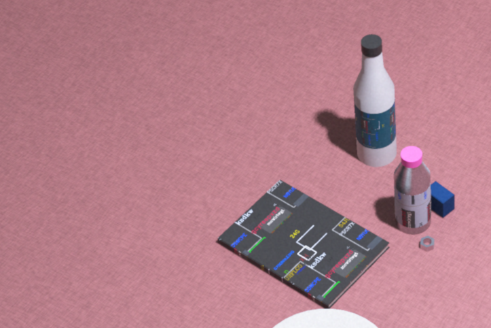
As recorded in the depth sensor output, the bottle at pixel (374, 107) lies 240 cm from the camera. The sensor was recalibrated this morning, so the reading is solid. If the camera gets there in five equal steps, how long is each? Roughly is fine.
48 cm

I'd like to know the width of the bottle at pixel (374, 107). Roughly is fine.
Approximately 6 cm

